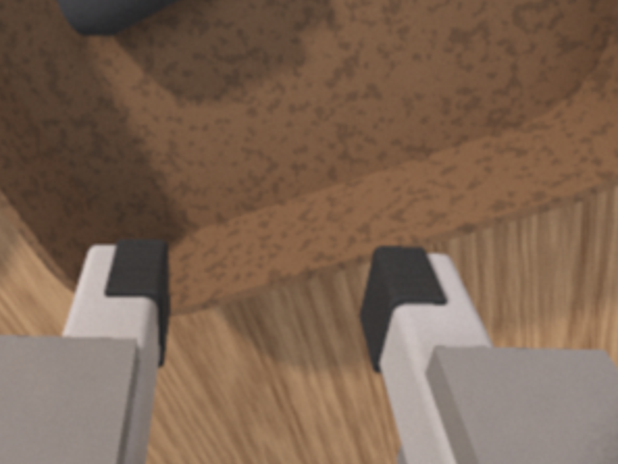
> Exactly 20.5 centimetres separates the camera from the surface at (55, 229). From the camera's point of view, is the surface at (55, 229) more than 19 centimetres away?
Yes
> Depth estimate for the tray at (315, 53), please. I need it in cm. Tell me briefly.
The camera is 21.2 centimetres from the tray at (315, 53).
